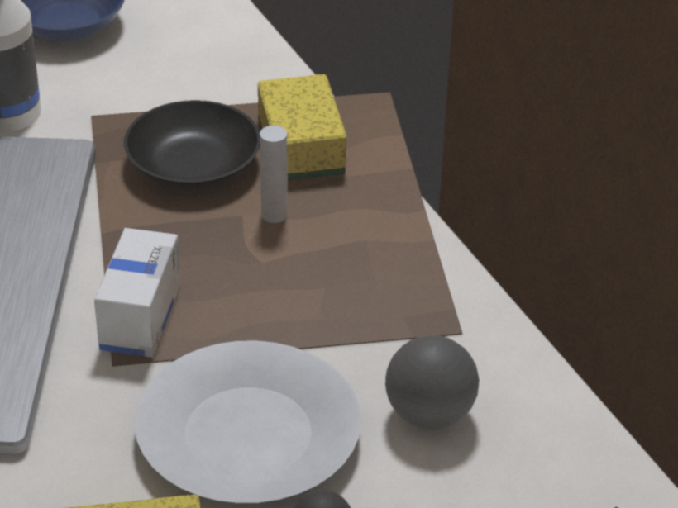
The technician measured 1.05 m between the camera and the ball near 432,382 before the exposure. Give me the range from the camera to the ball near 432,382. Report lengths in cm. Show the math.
Distance ~ 105.0 cm (given)
So the depth is 105.0 cm.
